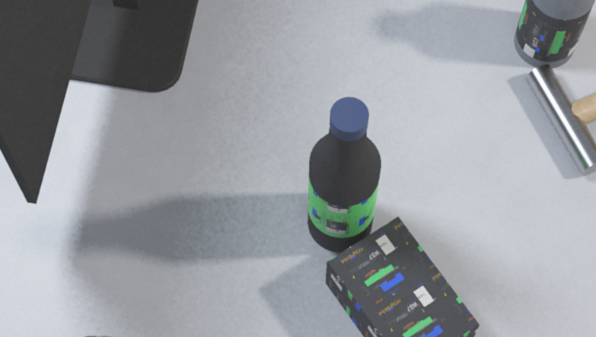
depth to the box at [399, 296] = 111 centimeters
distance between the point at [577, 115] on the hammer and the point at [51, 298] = 51 centimeters
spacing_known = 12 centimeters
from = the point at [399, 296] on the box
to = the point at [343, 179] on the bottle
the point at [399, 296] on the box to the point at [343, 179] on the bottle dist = 12 centimeters
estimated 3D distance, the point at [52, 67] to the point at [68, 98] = 15 centimeters
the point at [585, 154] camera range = 112 centimeters
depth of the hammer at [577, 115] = 114 centimeters
